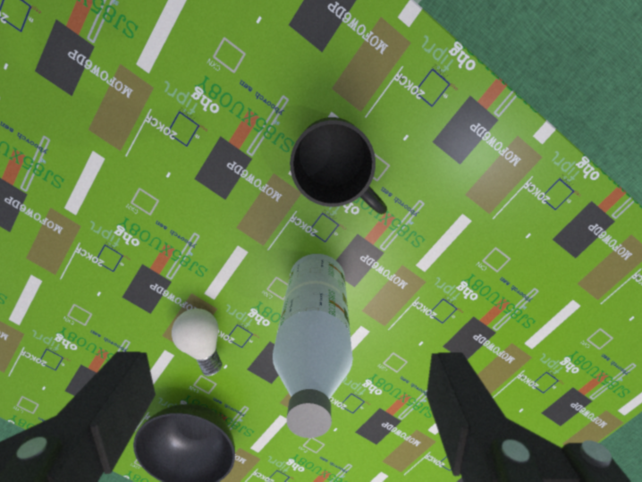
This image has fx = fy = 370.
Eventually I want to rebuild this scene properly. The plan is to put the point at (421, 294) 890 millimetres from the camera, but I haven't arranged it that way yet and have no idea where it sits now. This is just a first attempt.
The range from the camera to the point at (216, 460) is 520 millimetres.
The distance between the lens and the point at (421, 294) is 448 millimetres.
